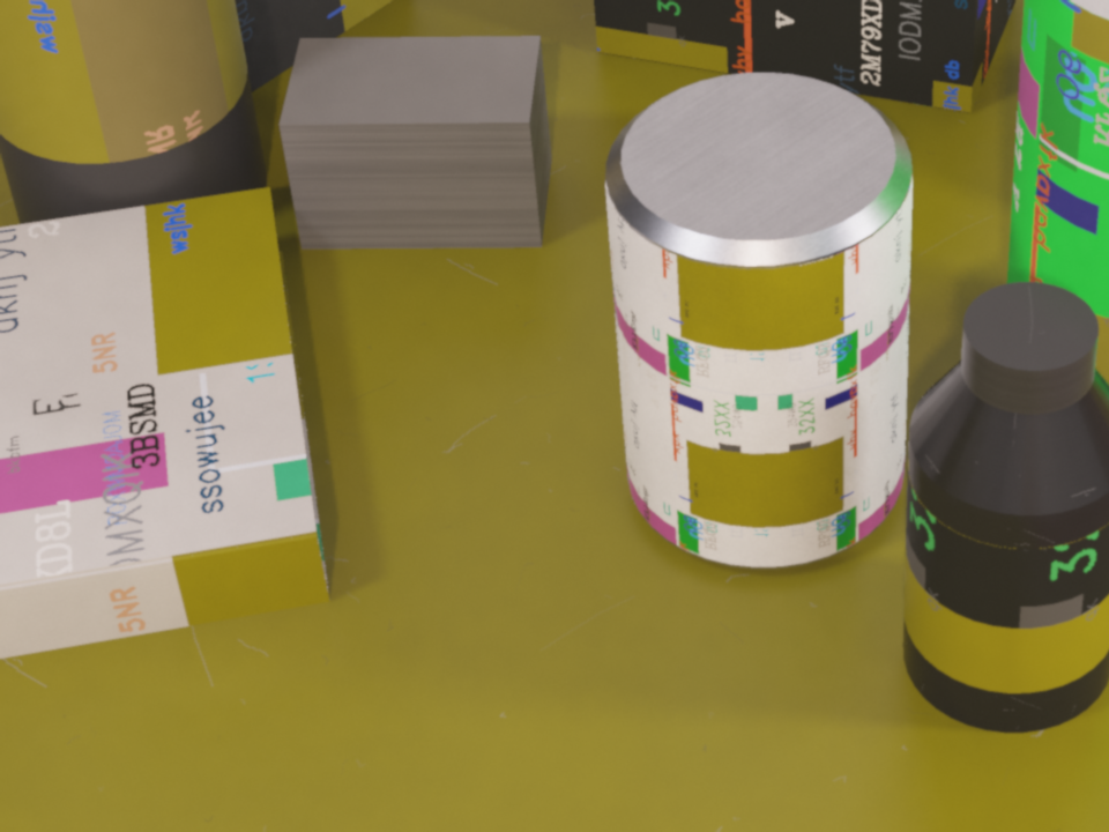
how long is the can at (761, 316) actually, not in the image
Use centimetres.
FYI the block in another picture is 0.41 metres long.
approx. 12.6 cm
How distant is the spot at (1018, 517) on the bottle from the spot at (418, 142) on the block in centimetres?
approx. 24.8 cm
